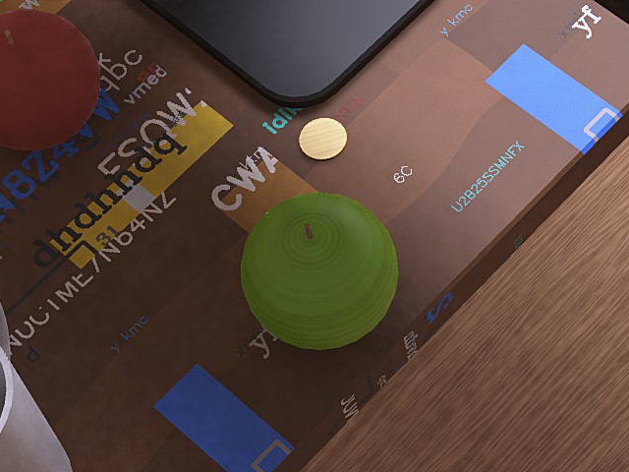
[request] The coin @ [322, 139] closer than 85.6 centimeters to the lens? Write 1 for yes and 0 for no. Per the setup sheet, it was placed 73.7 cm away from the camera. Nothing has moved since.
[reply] 1.
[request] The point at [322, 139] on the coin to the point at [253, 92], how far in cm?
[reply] 3.5 centimeters.
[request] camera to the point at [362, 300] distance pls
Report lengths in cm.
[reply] 66.4 centimeters.
